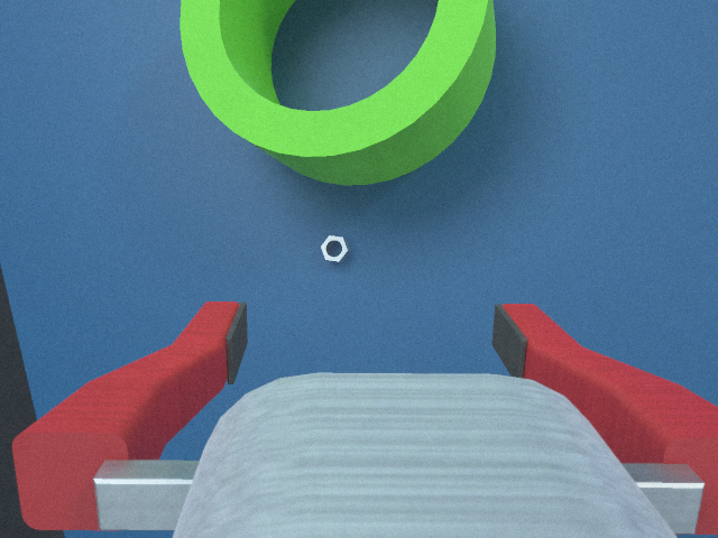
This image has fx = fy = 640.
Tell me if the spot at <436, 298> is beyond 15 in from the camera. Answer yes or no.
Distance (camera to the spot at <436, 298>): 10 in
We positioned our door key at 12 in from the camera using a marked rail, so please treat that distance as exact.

No.

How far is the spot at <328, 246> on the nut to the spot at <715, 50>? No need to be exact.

6 in.

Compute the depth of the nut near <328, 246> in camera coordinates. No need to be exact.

10 in.

